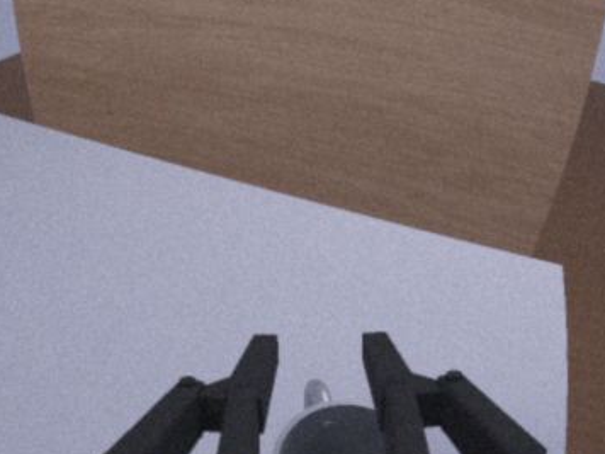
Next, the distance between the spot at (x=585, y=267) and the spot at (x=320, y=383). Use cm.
~172.6 centimeters
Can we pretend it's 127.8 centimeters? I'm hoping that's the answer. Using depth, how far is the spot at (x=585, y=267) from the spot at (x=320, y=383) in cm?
They're about 172.6 centimeters apart.
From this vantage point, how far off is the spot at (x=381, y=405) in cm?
Looks like 10.8 centimeters.
